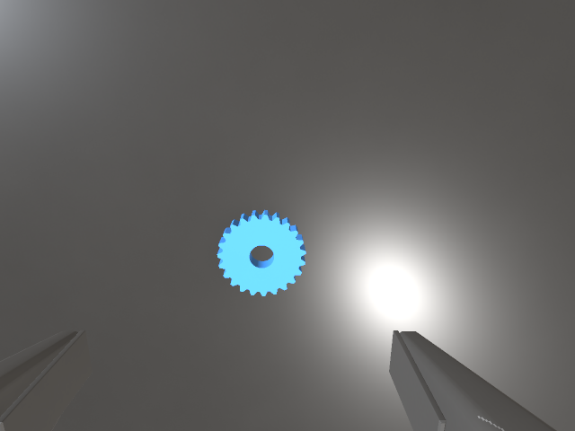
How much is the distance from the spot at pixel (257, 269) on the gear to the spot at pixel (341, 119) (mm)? 82mm
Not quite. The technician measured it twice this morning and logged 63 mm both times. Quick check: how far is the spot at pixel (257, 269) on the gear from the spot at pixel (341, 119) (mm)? 63mm
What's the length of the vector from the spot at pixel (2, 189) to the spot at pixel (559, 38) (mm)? 201mm
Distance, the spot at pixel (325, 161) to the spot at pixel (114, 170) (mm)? 76mm
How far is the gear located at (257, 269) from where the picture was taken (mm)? 136mm
